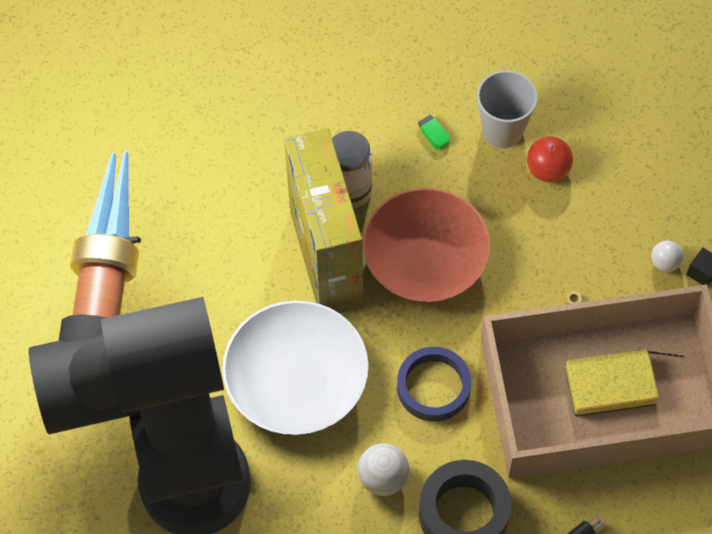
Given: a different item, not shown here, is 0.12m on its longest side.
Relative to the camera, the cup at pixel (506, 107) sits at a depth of 2.58m.
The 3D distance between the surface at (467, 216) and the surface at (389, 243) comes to 0.11m.
